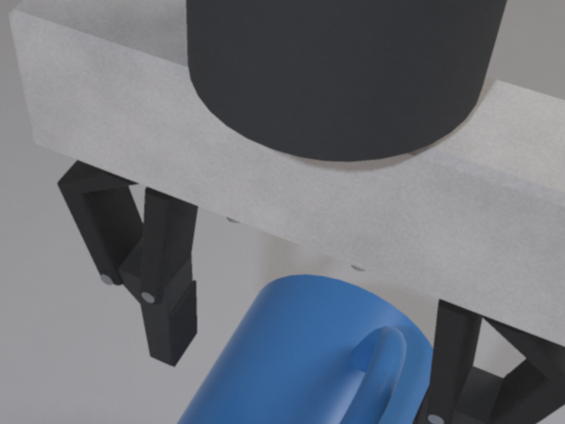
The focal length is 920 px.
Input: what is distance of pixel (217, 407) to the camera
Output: 30.9 cm.
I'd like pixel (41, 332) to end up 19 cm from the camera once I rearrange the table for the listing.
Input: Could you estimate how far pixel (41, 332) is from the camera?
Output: 50.3 cm.
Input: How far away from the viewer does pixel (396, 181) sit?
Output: 19.8 cm.
